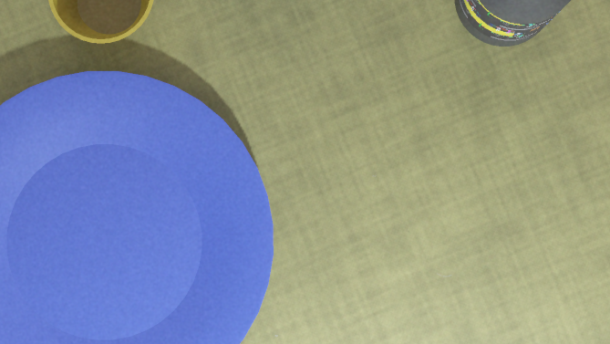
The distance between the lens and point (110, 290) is 5.6 feet.
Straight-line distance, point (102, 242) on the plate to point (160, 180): 0.2 feet.
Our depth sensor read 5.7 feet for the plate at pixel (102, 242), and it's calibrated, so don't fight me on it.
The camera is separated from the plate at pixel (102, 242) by 5.7 feet.
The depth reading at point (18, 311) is 5.7 feet.
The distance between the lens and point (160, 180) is 5.7 feet.
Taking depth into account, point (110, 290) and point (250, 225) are 0.4 feet apart.
